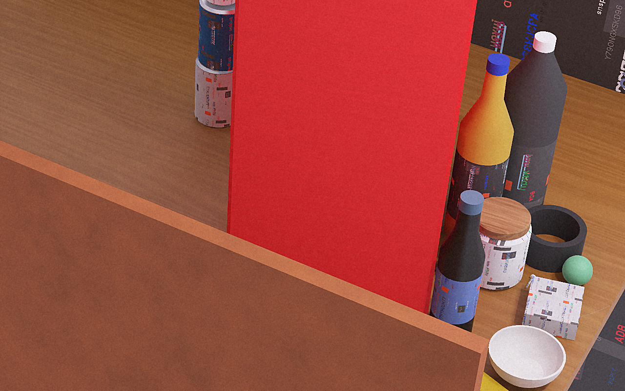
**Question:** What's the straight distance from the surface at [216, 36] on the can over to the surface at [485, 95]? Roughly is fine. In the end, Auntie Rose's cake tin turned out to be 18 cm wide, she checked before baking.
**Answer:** 45 cm

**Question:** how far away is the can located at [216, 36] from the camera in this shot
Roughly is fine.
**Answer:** 215 cm

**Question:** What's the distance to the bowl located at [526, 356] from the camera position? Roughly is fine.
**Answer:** 190 cm

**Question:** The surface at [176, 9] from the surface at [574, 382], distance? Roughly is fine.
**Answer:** 108 cm

